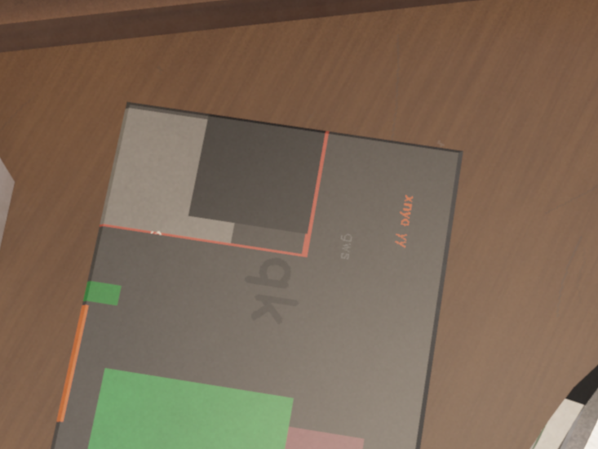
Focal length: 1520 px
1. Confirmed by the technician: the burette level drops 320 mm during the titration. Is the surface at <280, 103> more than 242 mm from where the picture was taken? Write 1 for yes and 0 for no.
1
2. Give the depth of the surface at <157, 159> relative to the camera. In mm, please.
268 mm
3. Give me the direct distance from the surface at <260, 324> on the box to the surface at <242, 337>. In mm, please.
4 mm
